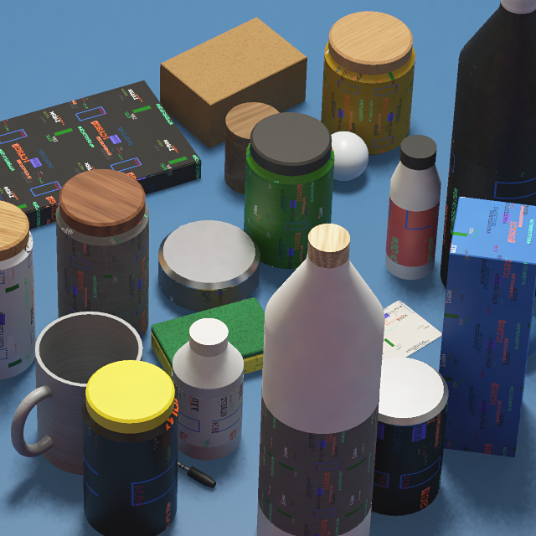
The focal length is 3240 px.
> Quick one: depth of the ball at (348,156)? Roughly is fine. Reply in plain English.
2.8m.
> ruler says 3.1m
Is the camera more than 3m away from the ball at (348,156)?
yes
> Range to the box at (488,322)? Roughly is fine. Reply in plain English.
The camera is 2.8m from the box at (488,322).
